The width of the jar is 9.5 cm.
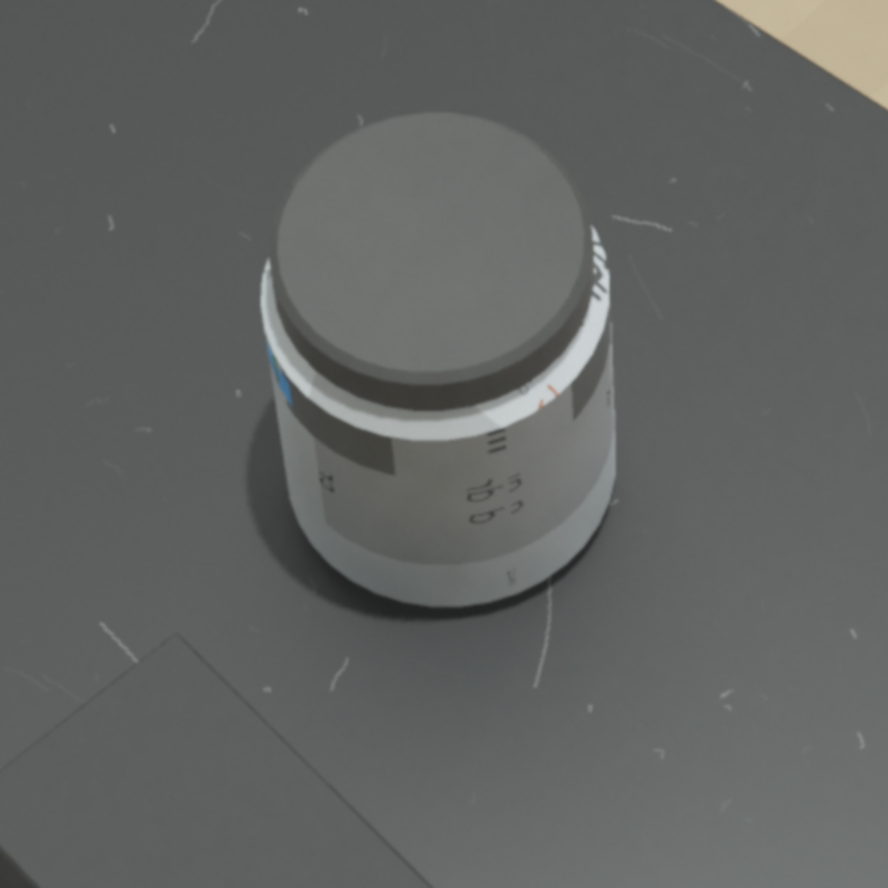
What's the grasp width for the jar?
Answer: It's 9.5 cm.
